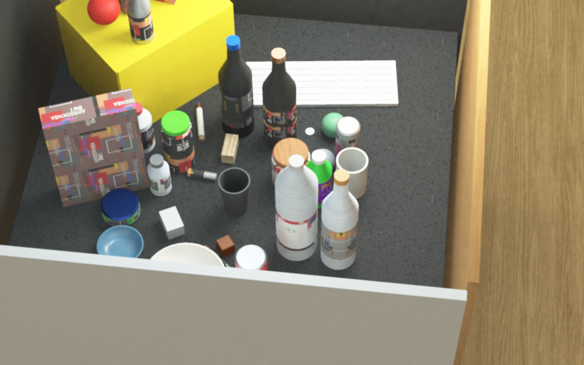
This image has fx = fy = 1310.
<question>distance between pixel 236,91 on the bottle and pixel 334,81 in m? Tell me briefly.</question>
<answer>Close to 0.31 meters.</answer>
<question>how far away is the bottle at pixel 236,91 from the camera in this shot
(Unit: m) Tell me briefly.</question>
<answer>Around 2.89 meters.</answer>
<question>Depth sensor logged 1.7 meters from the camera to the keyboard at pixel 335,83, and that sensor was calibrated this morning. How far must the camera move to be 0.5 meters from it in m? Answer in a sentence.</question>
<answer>That would be 1.2 meters.</answer>
